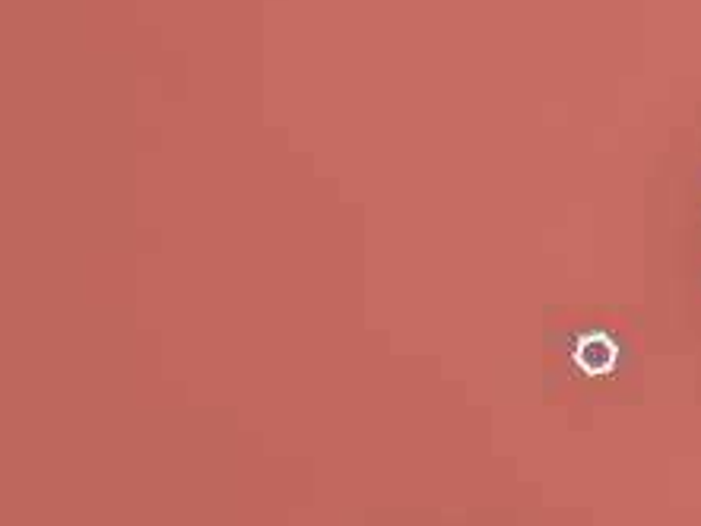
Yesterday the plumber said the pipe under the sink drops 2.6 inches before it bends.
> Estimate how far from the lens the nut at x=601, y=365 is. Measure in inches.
The camera is separated from the nut at x=601, y=365 by 16.6 inches.
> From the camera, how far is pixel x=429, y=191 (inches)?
The distance from the camera to pixel x=429, y=191 is 16.6 inches.
